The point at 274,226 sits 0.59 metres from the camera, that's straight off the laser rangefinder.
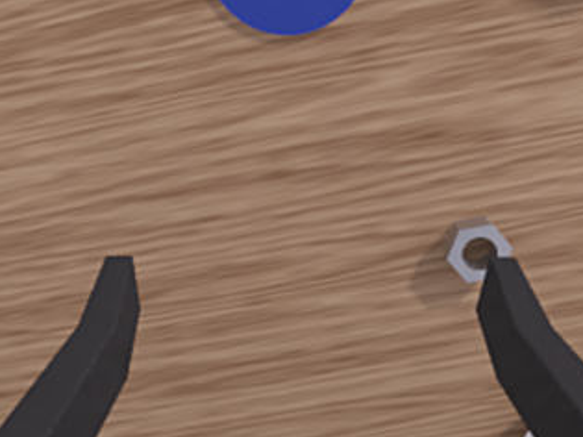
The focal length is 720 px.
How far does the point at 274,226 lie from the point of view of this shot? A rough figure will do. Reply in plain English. It's 0.59 metres away.
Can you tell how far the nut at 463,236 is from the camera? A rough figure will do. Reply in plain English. It's 0.56 metres away.
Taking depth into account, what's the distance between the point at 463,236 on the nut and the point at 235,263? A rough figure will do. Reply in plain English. I get 0.19 metres.
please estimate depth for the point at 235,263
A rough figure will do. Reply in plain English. The depth is 0.6 metres.
